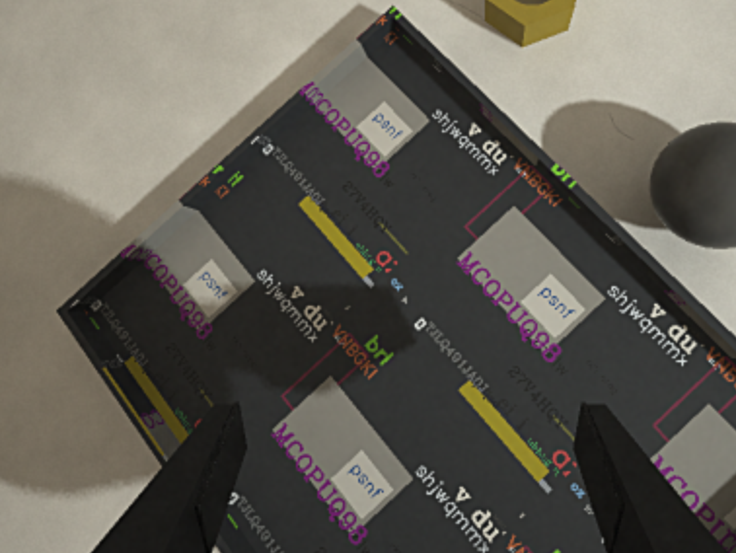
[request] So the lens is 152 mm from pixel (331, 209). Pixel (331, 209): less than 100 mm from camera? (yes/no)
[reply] no
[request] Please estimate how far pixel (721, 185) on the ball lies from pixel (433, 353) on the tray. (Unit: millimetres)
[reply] 80 mm
